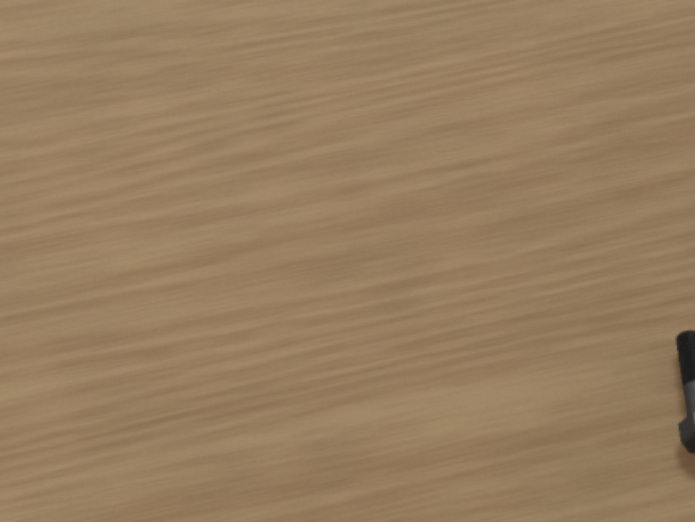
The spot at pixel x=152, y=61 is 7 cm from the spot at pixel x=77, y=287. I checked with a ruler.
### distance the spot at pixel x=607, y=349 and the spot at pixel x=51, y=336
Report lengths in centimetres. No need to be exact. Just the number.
13

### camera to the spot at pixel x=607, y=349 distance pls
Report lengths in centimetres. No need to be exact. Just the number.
87

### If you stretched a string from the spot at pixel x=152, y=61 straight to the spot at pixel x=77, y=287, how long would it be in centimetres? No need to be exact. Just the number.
7

